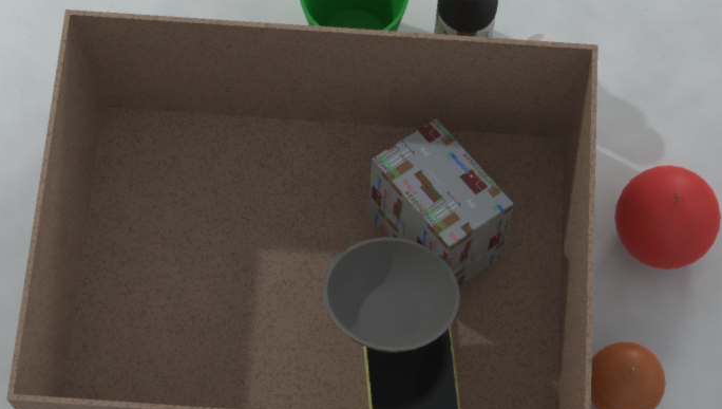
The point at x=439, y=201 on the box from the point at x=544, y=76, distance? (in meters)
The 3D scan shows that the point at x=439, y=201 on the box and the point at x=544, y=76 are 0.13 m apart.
0.13

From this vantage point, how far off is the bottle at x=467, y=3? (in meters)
1.3

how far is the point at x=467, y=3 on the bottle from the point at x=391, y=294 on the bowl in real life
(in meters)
0.25

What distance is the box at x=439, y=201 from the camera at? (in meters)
1.23

